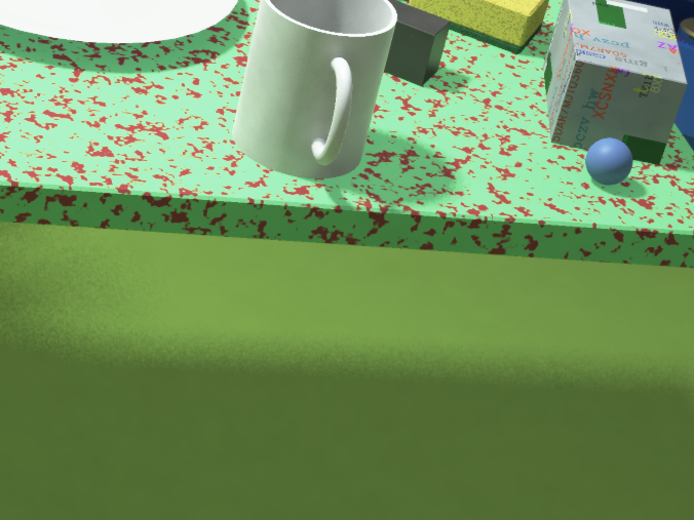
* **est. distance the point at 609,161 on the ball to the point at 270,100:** 0.8 feet
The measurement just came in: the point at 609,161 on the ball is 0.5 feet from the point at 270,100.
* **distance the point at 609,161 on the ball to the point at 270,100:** 0.5 feet
